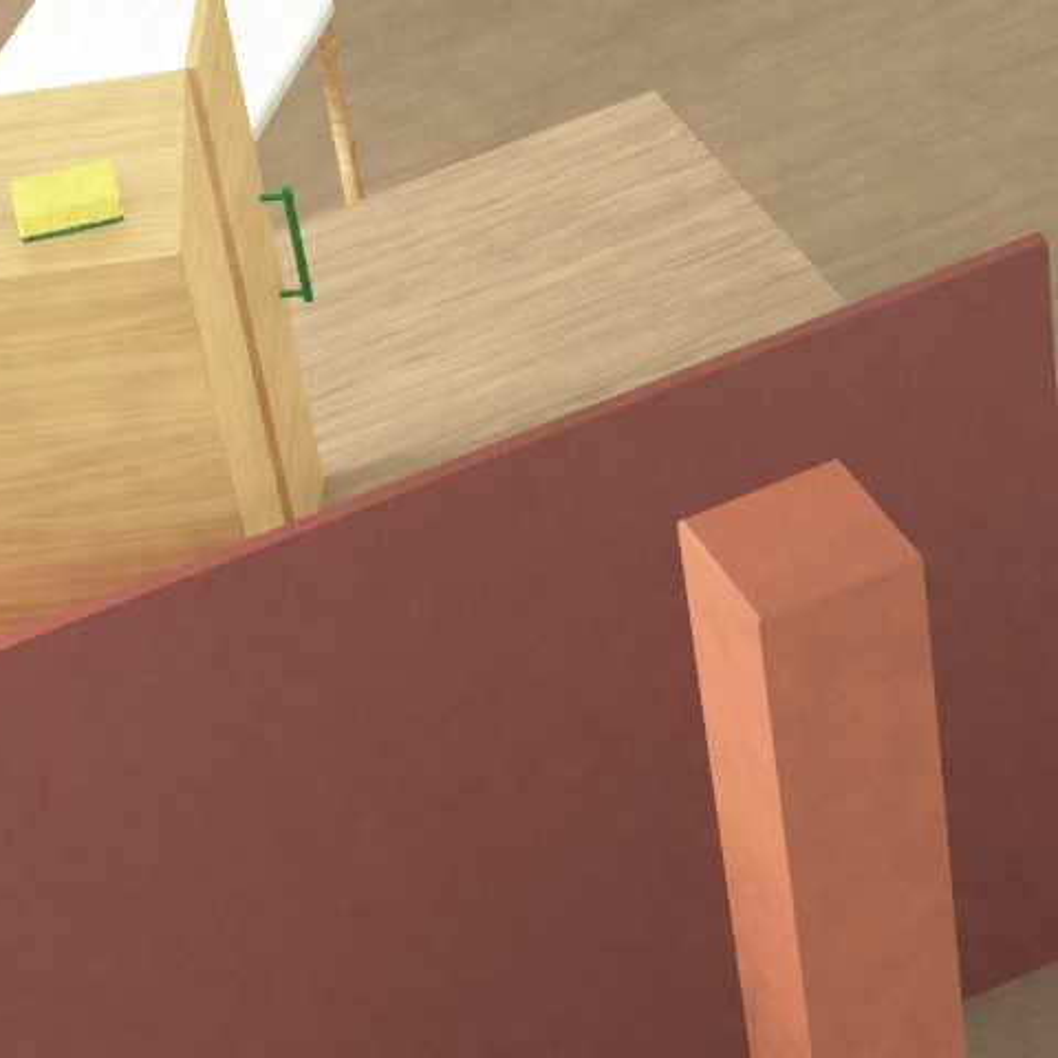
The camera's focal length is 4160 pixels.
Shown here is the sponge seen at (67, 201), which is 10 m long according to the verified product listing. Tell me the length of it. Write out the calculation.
10 m can't be right, so I'll go by the picture.
Depth ≈ 393.1 cm
Endpoints: (15, 213), (118, 190)
Size in pixels = sqrt((118 - 15)^2 + (213 - 190)^2) = 106 px
Physical size = depth * size in pixels / focal length = 393.1 * 106 / 4160 = 10.0 cm
